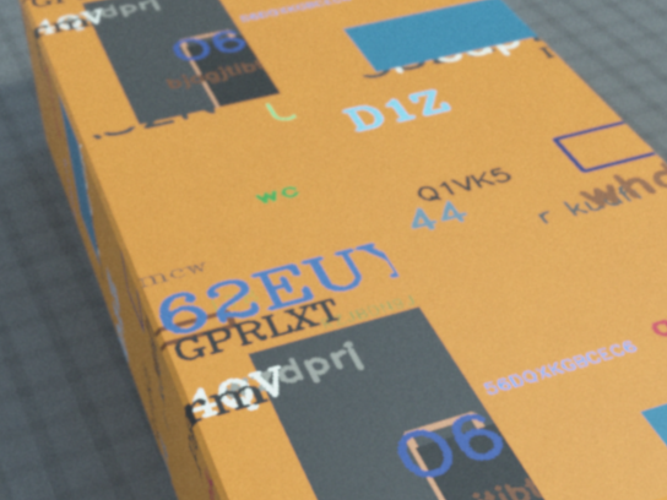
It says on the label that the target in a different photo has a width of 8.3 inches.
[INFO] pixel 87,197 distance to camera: 9.1 inches
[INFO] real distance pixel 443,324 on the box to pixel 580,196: 1.5 inches
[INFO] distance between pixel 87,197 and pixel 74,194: 1 inch
